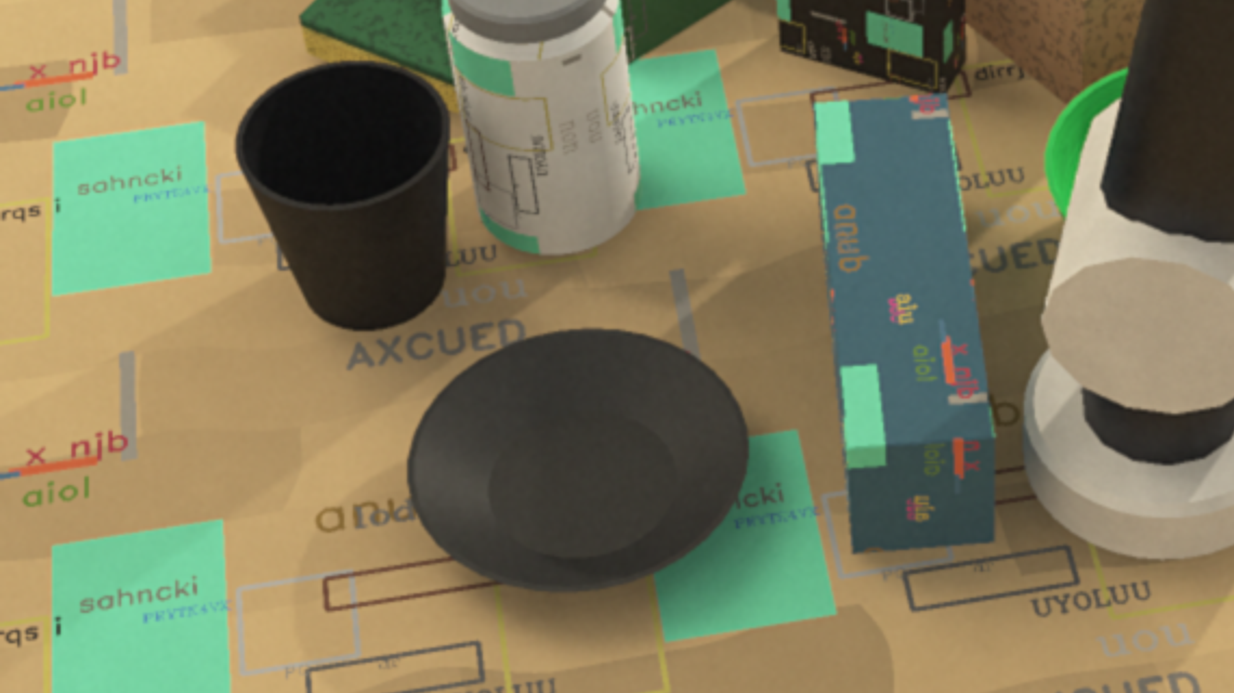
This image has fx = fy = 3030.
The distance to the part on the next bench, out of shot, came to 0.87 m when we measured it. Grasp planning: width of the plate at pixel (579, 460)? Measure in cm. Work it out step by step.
Depth ≈ 124.8 cm
Edge pixels: (409, 493), (745, 426)
Size in pixels = √((745 - 409)² + (493 - 426)²) = 343 px
Physical size = depth · size in pixels / focal length = 124.8 · 343 / 3030 = 14.1 cm
